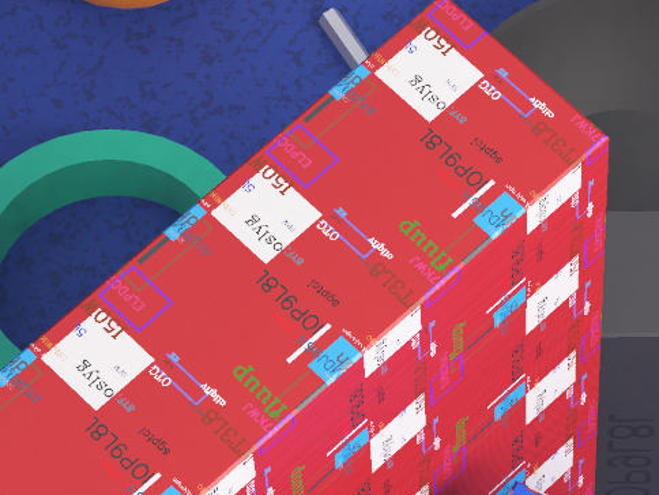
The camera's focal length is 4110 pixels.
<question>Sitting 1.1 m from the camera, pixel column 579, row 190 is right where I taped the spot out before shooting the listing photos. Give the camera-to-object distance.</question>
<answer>1.1 m.</answer>
